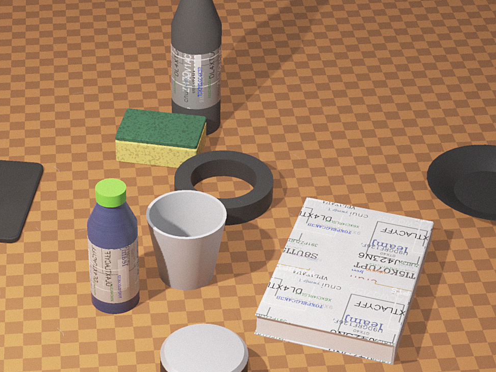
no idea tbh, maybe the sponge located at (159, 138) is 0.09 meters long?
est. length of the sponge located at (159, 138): 0.11 meters.
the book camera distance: 1.4 meters.
